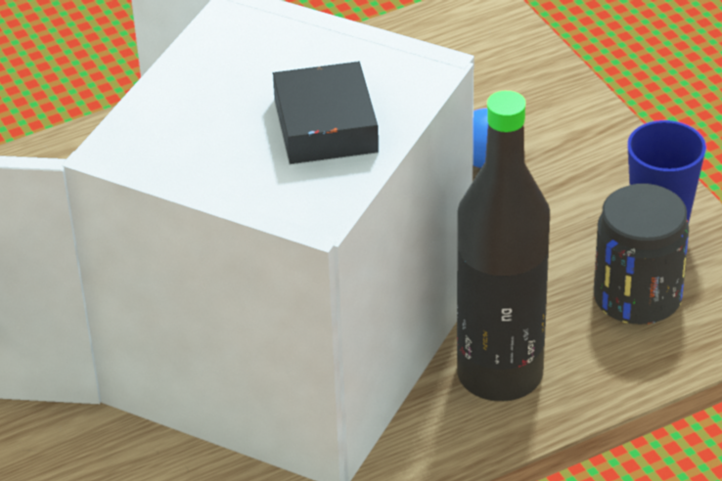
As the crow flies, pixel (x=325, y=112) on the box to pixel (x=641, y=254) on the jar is 1.1 feet.
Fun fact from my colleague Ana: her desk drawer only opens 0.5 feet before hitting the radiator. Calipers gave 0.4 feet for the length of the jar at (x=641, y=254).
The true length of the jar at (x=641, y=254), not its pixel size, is 0.4 feet.
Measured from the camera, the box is 5.7 feet away.
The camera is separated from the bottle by 5.9 feet.
